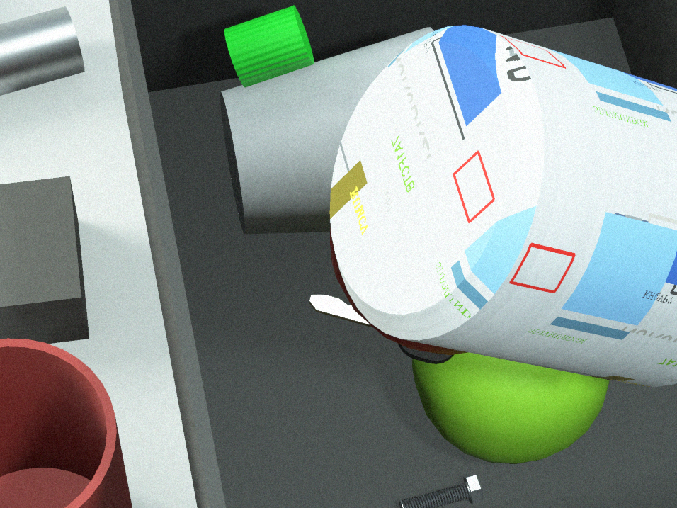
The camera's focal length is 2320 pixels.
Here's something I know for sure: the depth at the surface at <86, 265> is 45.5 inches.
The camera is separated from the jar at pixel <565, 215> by 31.5 inches.
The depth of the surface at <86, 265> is 45.5 inches.
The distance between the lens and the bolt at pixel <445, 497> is 42.3 inches.
